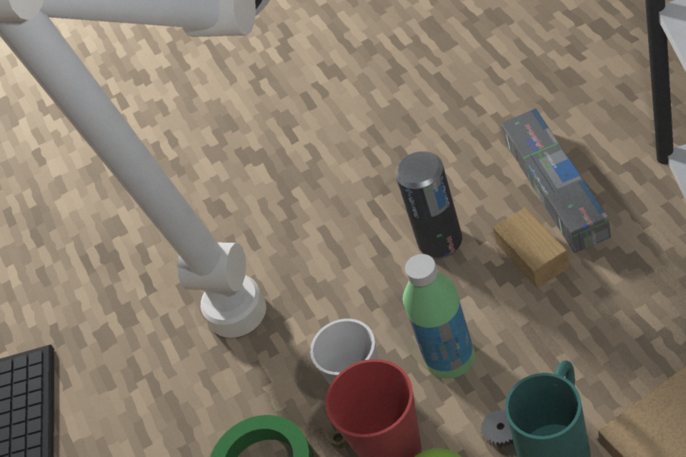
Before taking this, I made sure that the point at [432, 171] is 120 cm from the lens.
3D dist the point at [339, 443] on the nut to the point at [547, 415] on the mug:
20 cm
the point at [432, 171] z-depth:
120 cm
